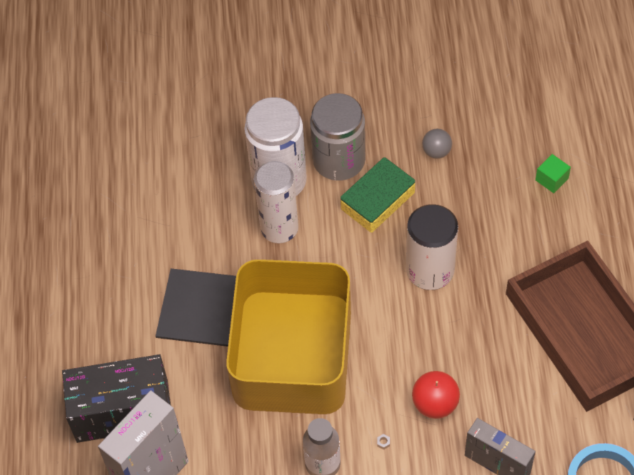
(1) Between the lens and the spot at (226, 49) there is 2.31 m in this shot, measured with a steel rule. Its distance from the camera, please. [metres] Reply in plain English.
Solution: That's given as 2.31 m.
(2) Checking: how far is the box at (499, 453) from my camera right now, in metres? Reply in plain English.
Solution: Depth: 1.89 m.
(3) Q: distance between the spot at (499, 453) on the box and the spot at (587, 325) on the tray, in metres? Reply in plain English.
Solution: I get 0.26 m.
